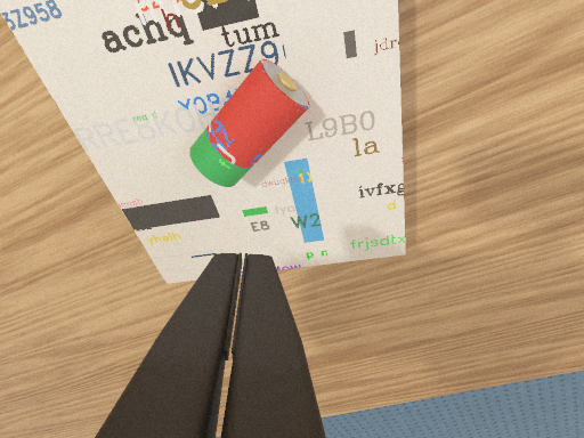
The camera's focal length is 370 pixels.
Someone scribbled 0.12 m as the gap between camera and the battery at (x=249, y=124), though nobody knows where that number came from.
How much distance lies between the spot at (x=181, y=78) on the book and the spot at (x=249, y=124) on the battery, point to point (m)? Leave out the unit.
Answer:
0.042
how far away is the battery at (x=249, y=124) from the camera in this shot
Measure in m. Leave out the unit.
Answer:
0.141
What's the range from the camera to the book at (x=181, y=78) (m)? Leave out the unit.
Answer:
0.157
